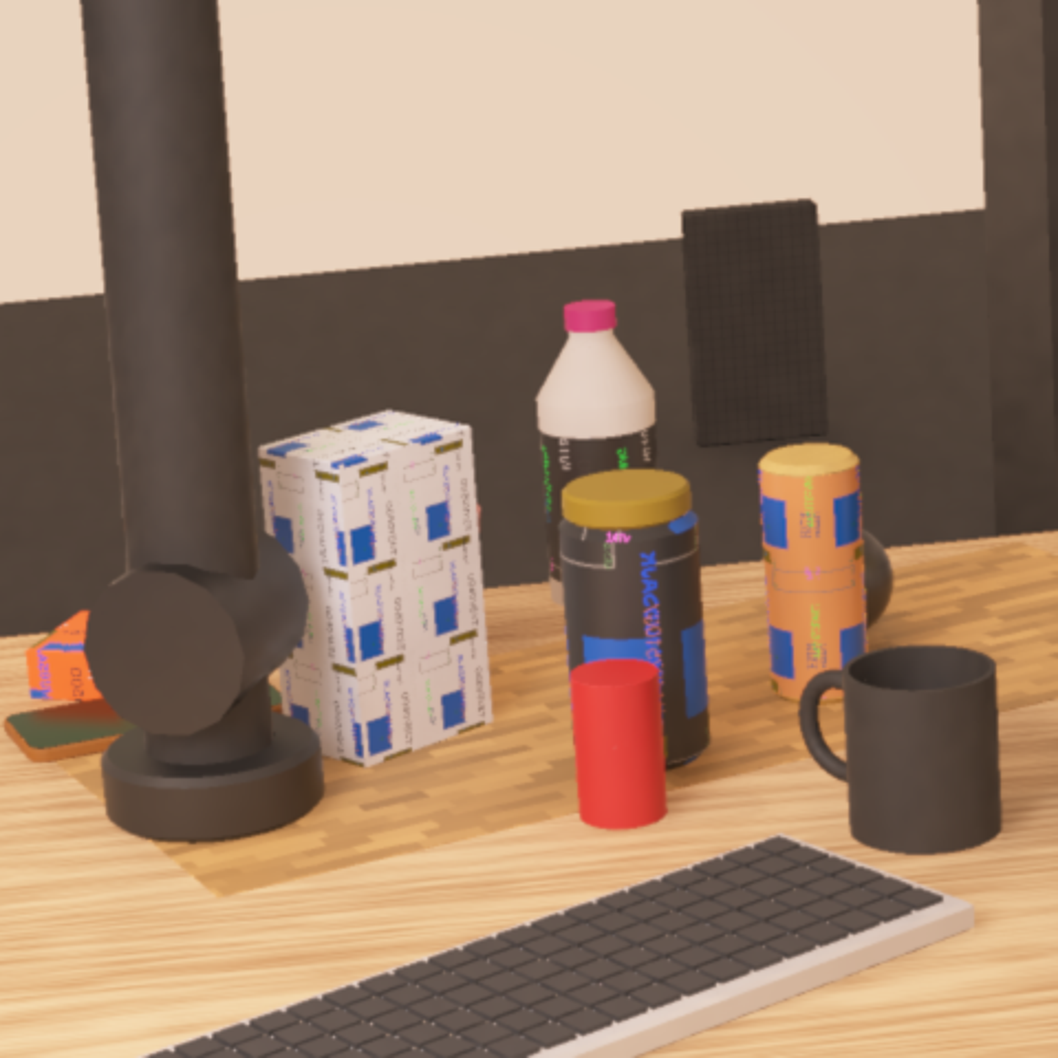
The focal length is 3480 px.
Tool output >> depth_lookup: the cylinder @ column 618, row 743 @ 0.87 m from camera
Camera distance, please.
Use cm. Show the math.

Depth = 87.0 cm (your figure)
There's nothing to calculate: the depth is 87.0 cm.
